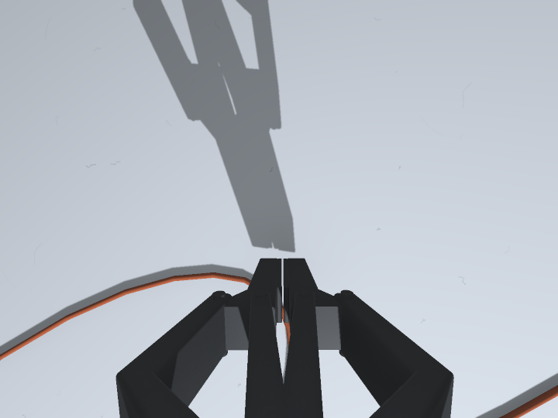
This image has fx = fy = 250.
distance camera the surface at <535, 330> Approximately 136mm.
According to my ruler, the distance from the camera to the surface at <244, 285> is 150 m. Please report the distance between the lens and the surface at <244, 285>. 150 m can't be right. It looks like about 152mm.
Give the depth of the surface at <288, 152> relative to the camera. Approximately 152mm.
